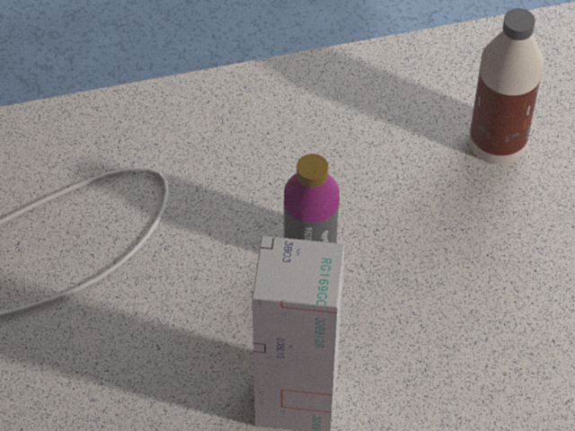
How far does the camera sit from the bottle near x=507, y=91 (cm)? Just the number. 155
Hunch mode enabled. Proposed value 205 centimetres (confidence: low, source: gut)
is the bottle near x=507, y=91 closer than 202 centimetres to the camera yes
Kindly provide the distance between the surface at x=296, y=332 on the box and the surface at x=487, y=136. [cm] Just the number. 39
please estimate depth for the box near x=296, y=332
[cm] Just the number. 132
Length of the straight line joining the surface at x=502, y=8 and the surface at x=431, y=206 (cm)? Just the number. 119
